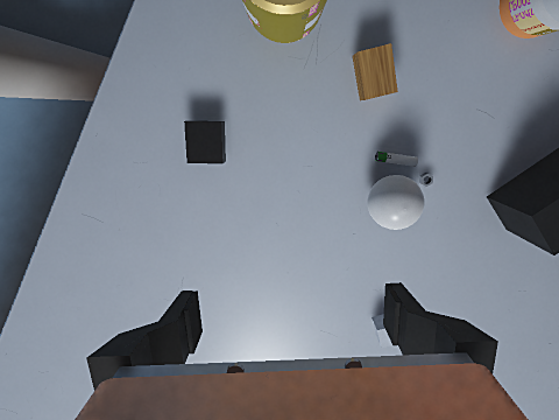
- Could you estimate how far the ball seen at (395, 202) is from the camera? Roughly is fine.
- 31 cm
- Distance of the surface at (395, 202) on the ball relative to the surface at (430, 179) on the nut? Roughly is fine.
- 7 cm
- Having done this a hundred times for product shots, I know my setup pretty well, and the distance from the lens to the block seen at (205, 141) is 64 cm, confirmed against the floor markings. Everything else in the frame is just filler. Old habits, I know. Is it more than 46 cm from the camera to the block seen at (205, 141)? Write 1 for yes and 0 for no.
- 1
